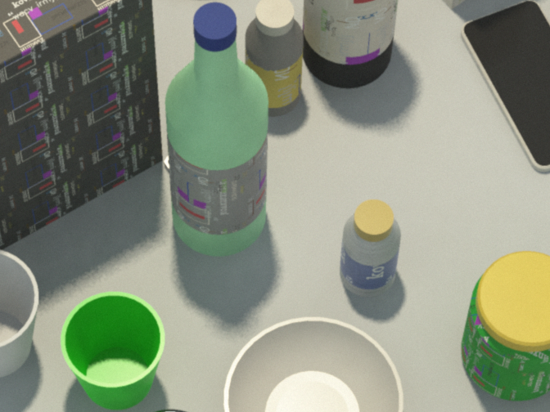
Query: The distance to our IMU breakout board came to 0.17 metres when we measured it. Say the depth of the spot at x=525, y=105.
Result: roughly 1.85 metres
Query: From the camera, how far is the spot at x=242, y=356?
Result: roughly 1.72 metres
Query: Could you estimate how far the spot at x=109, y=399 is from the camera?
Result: roughly 1.7 metres
